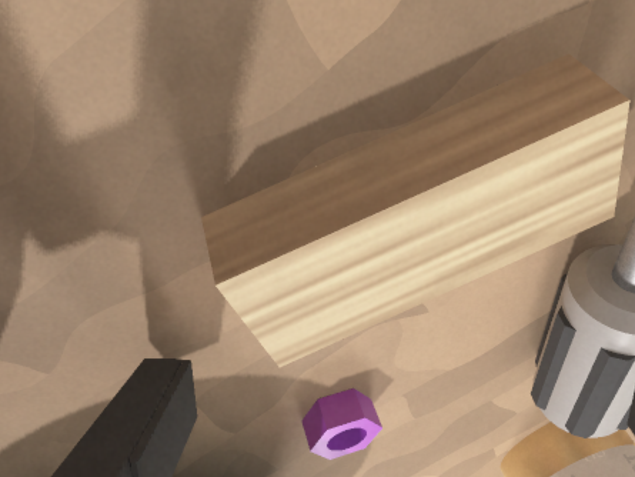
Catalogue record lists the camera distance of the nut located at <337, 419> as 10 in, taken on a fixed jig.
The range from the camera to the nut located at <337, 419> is 10 in.
